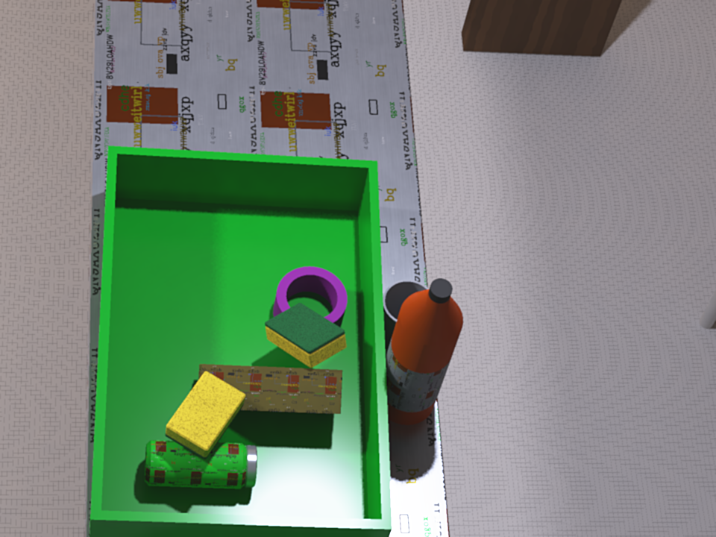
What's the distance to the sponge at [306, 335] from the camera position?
281cm
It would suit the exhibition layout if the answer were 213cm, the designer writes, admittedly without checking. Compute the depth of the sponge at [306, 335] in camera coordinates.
281cm
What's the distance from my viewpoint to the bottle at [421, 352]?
271cm
